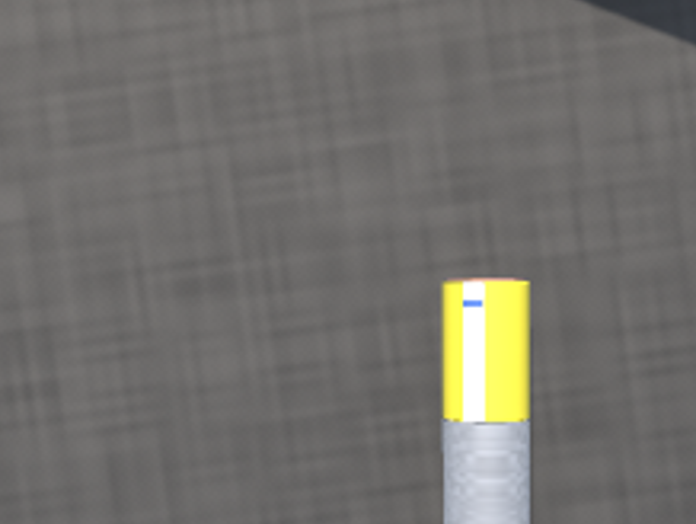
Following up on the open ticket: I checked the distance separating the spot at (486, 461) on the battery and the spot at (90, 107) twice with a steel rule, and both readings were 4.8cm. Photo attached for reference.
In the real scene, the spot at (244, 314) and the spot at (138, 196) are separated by 1.5cm, point to point.
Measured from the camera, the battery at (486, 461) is 12.5cm away.
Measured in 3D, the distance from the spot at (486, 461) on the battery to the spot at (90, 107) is 4.8cm.
